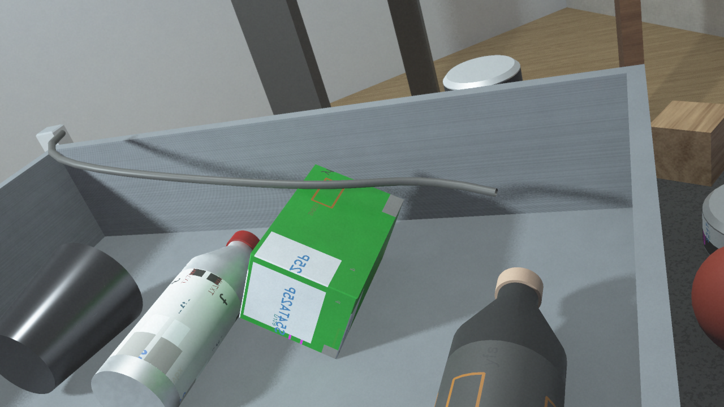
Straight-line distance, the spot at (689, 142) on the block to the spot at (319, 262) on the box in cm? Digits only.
31.4
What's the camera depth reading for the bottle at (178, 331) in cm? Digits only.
45.4
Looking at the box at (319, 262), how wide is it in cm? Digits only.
8.1
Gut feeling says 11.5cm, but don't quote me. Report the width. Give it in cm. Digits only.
8.1
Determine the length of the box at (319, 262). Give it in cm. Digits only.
12.2
